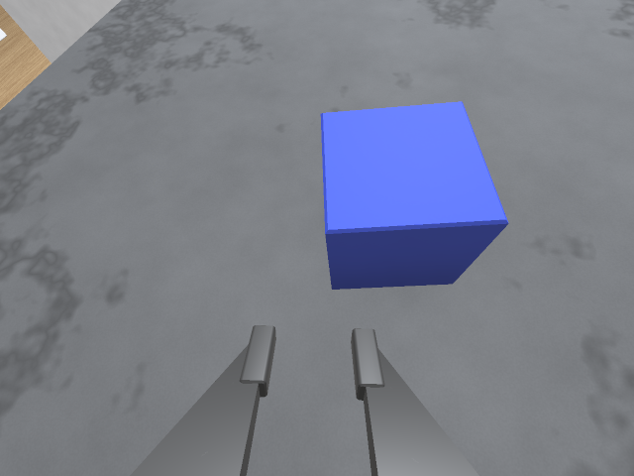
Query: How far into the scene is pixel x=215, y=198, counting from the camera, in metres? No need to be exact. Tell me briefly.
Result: Around 0.17 m.
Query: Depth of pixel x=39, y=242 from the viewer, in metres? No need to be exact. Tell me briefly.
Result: Roughly 0.16 m.
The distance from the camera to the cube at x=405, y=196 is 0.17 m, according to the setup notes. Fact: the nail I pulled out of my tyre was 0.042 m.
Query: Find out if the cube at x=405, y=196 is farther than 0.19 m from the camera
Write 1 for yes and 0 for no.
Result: 0
